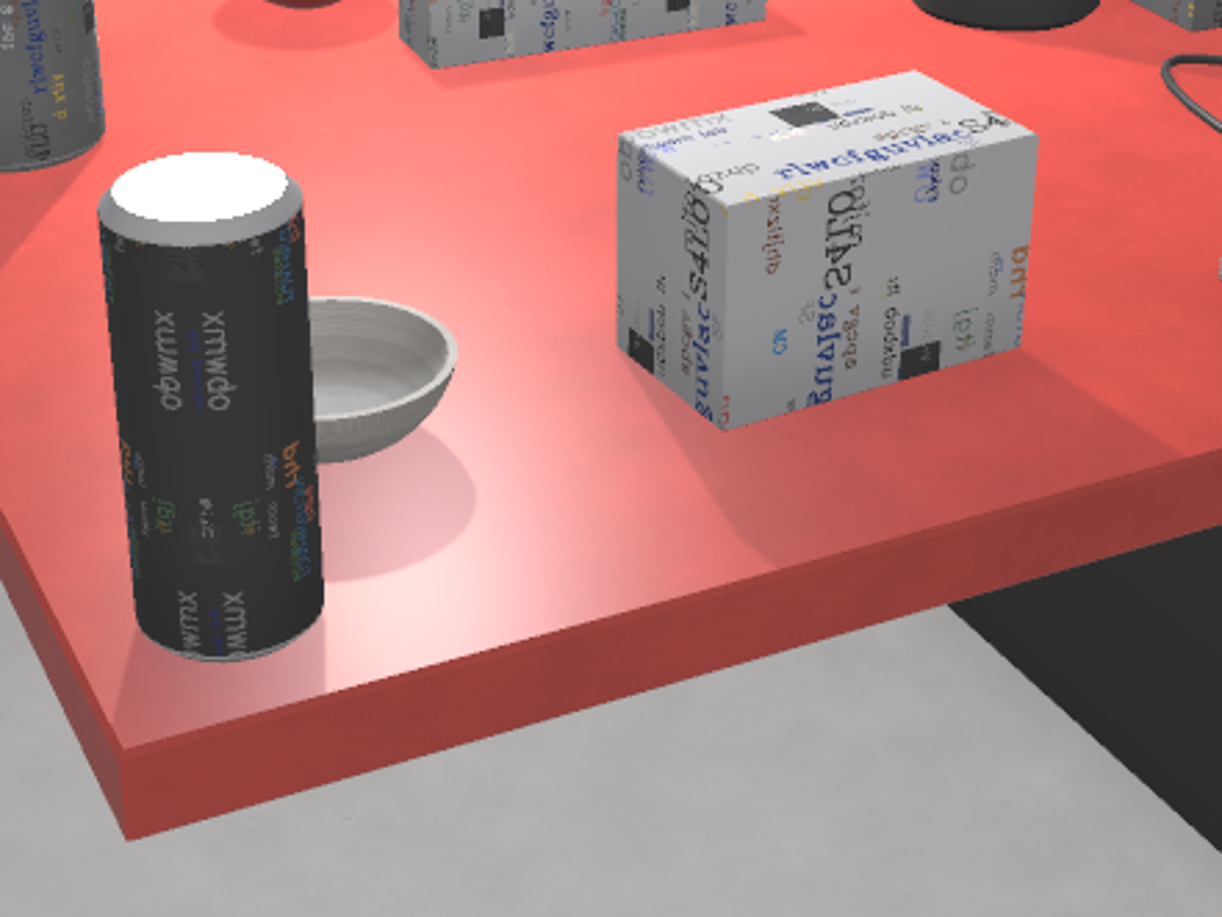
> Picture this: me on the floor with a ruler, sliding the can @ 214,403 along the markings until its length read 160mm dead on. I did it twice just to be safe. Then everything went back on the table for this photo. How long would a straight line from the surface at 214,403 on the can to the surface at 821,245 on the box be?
about 264mm
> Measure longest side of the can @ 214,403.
160mm
